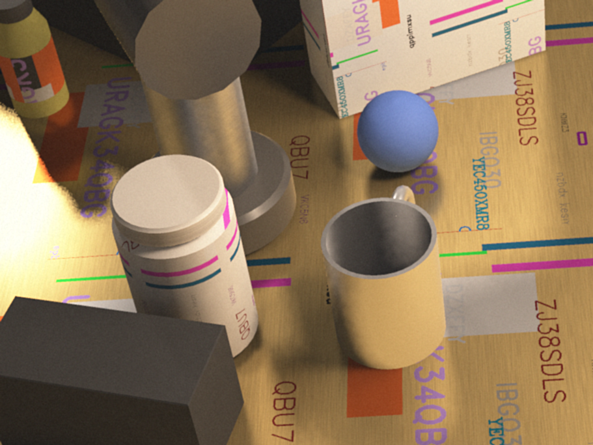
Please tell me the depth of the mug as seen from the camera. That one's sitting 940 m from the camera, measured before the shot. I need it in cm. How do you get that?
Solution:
940 m can't be right, so I'll go by the picture.
Actual span ≈ 10.5 cm
Opposite edges: (372, 198), (401, 367)
Apparent span = √((401 − 372)² + (367 − 198)²) = 171 px
Focal length ≈ 1530 px
Distance = focal length × actual span / apparent span = 1530 × 10.5 / 171 = 93.9 cm
